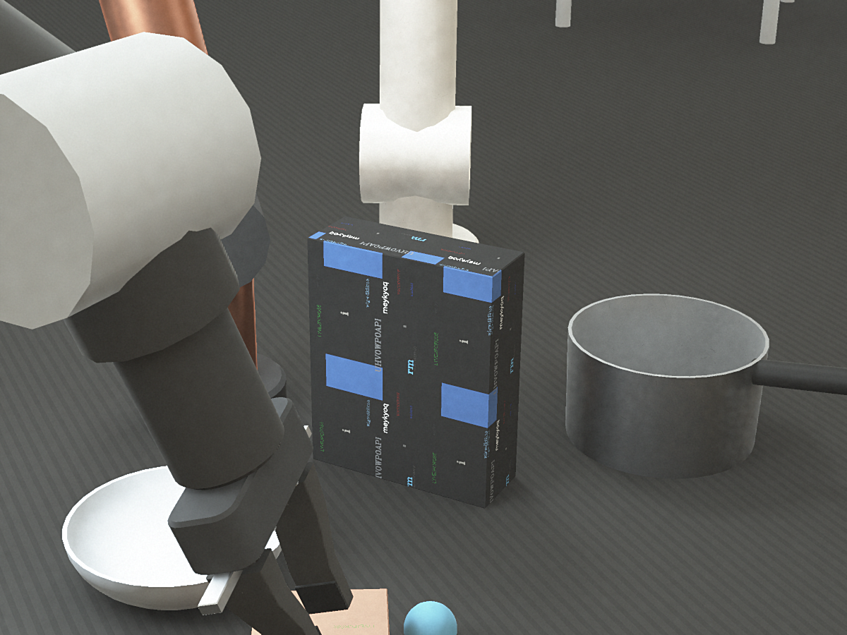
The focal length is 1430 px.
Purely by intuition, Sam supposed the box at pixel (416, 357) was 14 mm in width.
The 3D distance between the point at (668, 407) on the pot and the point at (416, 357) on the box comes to 212 mm.
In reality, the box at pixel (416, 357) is 172 mm wide.
